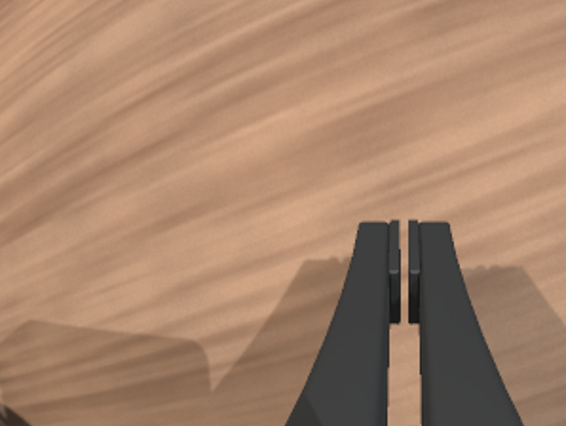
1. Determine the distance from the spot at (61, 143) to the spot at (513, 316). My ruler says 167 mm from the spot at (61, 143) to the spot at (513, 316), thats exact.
167 mm
